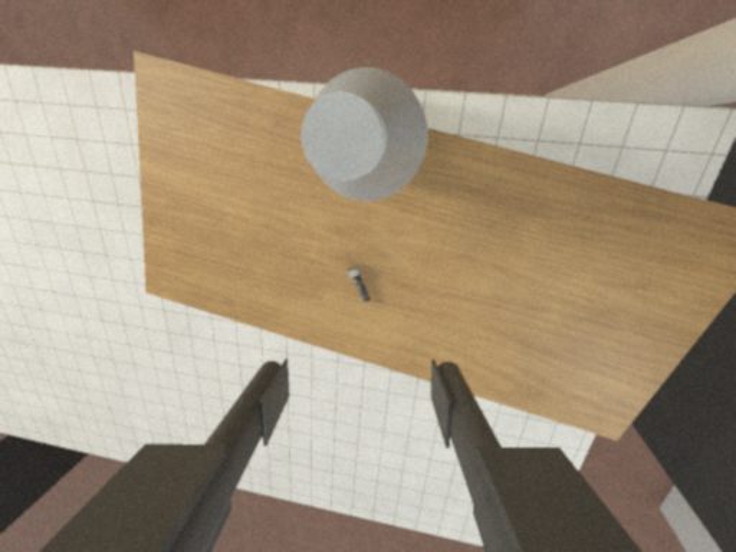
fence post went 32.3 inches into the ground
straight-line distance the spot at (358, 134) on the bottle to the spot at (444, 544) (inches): 92.4
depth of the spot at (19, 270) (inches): 15.1
